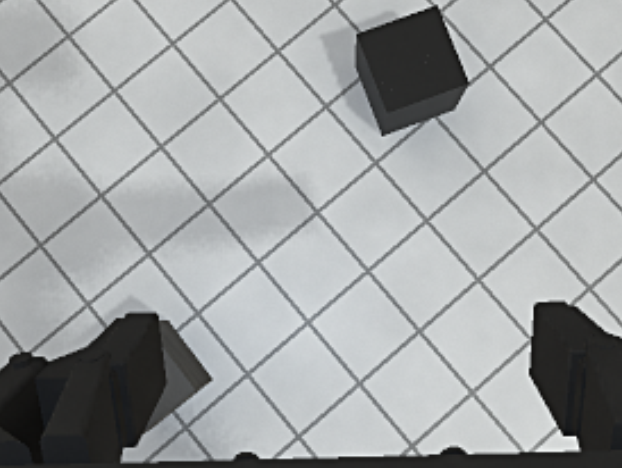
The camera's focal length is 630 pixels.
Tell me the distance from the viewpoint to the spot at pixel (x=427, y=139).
Roughly 34cm from the viewpoint.

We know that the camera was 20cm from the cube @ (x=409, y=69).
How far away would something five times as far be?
Going by the figure you gave, it's 100cm.

